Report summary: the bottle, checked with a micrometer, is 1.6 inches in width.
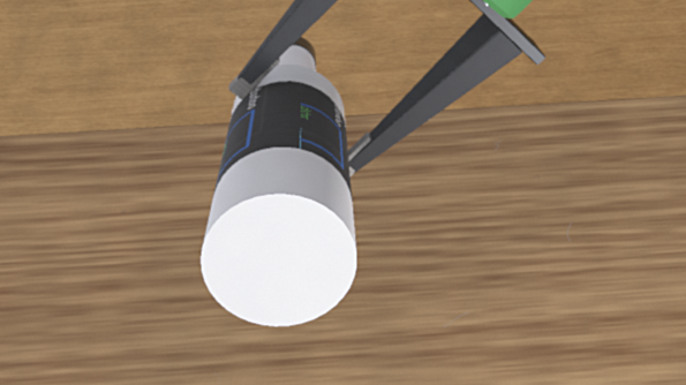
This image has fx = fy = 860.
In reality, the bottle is 1.6 inches wide.
